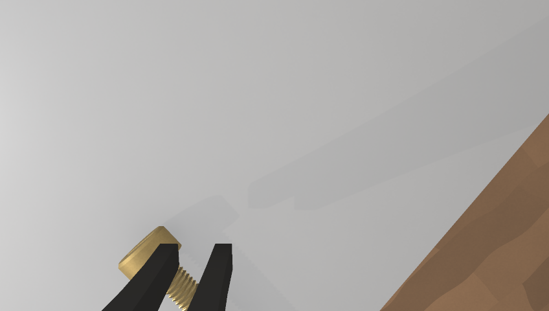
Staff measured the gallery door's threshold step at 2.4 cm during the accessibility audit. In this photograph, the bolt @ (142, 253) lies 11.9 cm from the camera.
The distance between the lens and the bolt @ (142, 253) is 11.9 cm.
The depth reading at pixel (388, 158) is 12.6 cm.
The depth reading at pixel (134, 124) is 12.8 cm.
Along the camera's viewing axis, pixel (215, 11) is 12 cm out.
